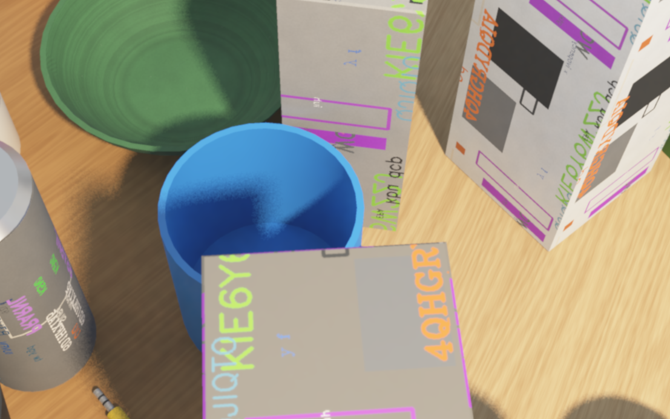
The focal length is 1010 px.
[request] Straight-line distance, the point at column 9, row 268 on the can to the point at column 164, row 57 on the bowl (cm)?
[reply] 22 centimetres
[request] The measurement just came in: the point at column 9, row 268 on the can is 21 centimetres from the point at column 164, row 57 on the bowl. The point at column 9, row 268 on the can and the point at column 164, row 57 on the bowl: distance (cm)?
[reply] 21 centimetres
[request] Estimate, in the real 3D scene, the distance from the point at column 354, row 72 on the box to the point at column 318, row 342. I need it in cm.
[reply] 16.1 centimetres
